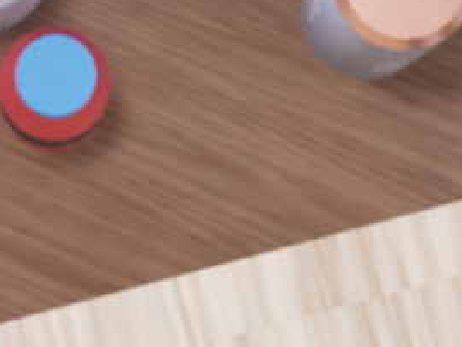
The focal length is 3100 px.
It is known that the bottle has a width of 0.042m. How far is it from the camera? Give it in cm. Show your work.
True span = 4.2 cm (as stated)
Endpoints: (1, 71), (105, 105)
Span in the image = sqrt((105 - 1)^2 + (105 - 71)^2) = 109 px
Depth = focal length * true span / span in the image = 3100 * 4.2 / 109 = 119.4 cm
